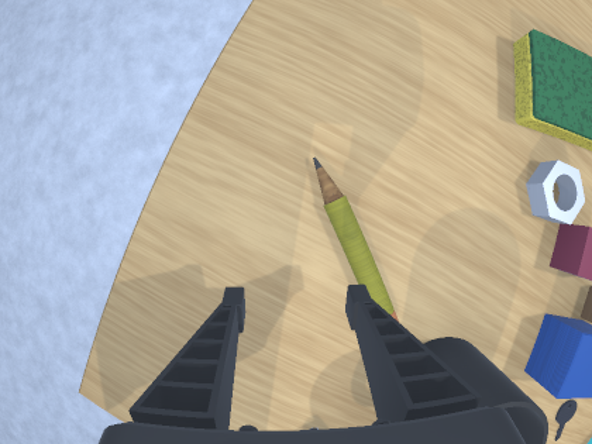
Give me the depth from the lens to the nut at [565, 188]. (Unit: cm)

About 19.8 centimetres

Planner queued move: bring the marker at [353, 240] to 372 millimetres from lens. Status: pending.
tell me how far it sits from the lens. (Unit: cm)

About 19.8 centimetres

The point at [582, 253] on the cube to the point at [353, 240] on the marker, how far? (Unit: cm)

About 16 centimetres

